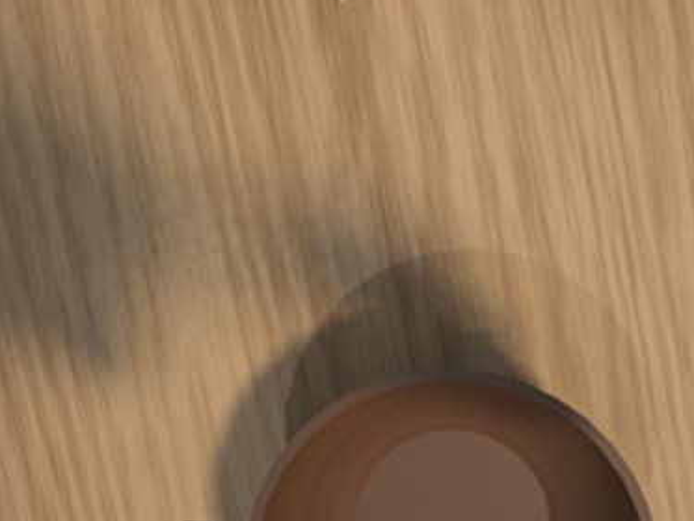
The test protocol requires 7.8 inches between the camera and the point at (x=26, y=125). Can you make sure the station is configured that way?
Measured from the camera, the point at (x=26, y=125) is 9.9 inches away.
